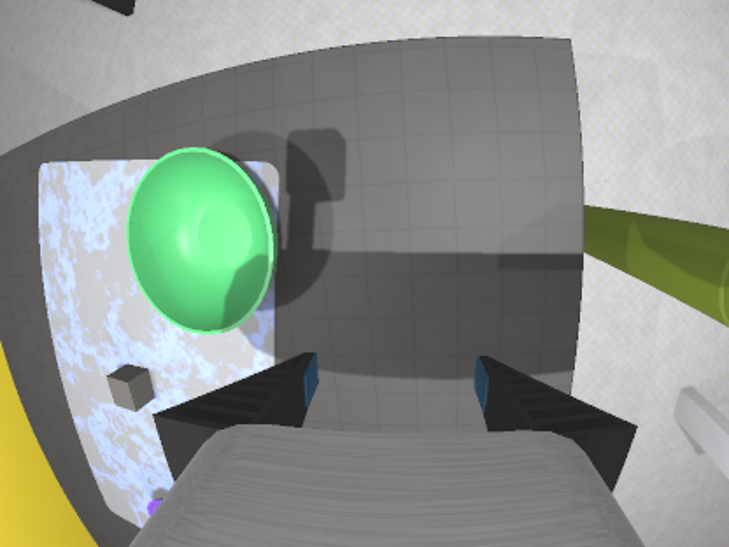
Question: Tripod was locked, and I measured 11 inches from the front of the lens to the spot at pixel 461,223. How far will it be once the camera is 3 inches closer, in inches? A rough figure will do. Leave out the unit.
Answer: 8

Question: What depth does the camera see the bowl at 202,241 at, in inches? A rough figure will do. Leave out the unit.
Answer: 13

